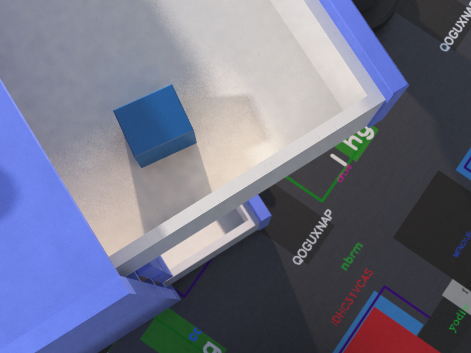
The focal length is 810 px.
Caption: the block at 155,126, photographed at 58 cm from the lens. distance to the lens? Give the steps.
Distance from the camera: about 58.0 cm (as stated)
So the depth is 58.0 cm.
